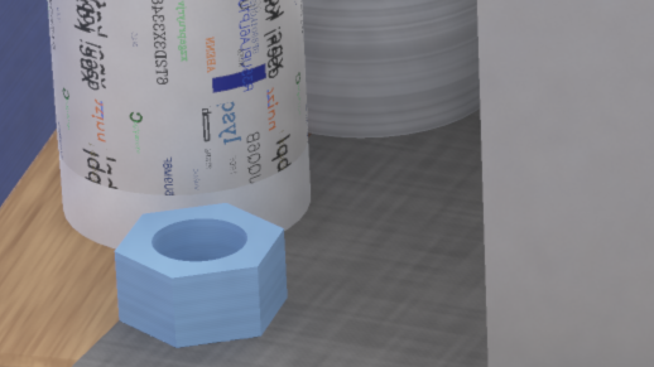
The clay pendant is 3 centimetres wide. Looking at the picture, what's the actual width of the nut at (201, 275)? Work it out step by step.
Distance from the camera ≈ 117.1 cm
Edge pixels: (116, 281), (285, 269)
Size in the image = √((285 − 116)² + (281 − 269)²) = 169 px
Focal length ≈ 5450 px
Physical size = distance from the camera × size in the image ÷ focal length = 117.1 × 169 ÷ 5450 = 3.6 cm
